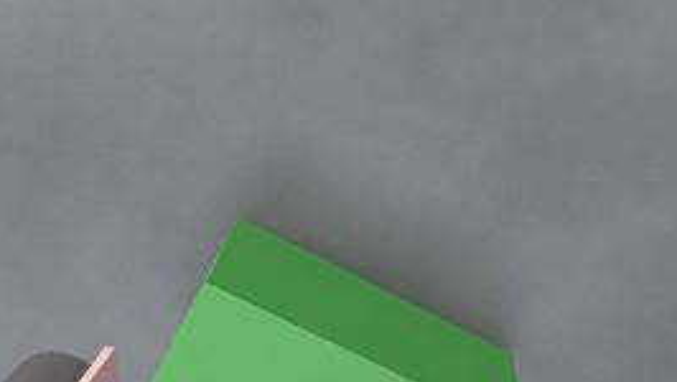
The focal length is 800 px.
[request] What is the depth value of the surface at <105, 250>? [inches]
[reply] ~7.7 inches
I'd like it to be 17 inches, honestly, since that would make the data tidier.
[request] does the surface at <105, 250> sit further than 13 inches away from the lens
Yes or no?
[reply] No
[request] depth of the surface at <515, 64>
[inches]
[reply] ~6.7 inches
